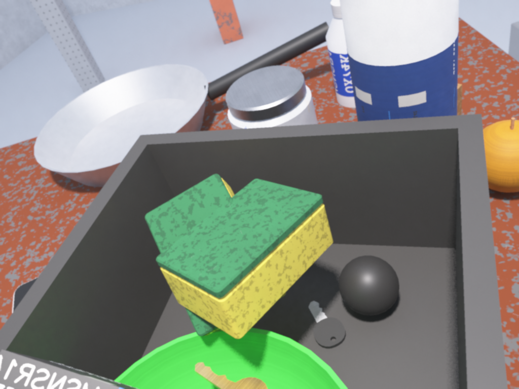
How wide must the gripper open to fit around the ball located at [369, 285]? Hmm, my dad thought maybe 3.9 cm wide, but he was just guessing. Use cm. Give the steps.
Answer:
Depth: about 32.5 cm
Endpoints: (338, 285), (399, 285)
Size in the image = 399 - 338 = 61 px
Focal length: about 460 px
Real size = depth * size in the image / focal length = 32.5 * 61 / 460 = 4.3 cm
